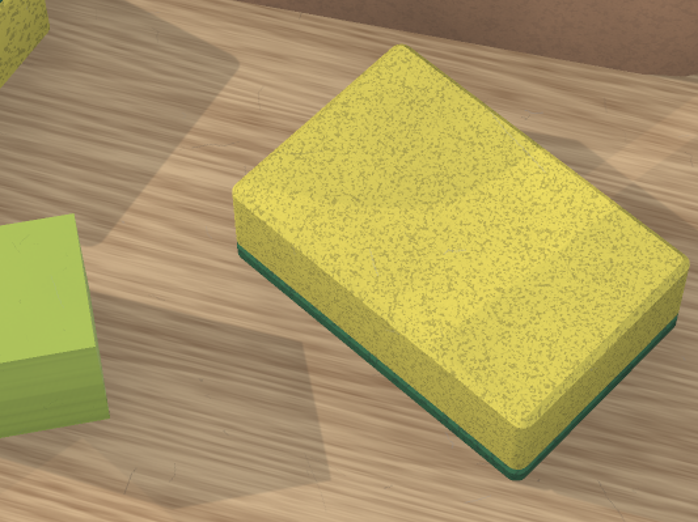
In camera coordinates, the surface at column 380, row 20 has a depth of 27.4 in.
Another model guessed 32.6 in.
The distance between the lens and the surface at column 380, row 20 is 27.4 in.
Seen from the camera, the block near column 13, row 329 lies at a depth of 23.7 in.
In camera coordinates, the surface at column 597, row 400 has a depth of 24.8 in.
